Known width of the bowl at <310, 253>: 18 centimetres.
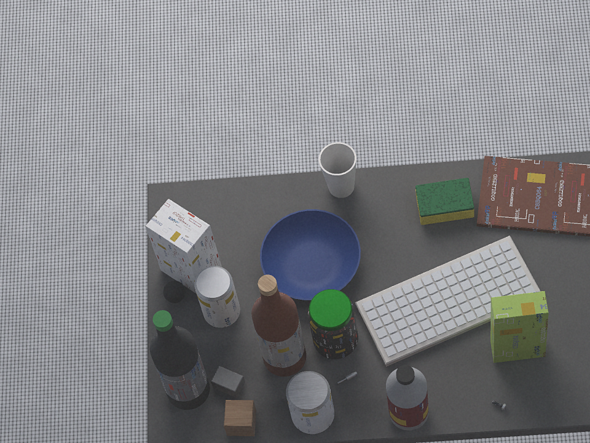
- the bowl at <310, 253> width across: 18 centimetres
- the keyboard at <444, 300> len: 31 centimetres
